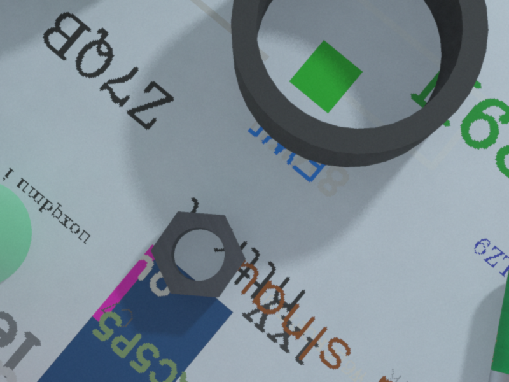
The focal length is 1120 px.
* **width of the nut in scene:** 0.032 meters
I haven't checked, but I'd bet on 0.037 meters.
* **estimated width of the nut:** 0.032 meters
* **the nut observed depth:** 0.437 meters
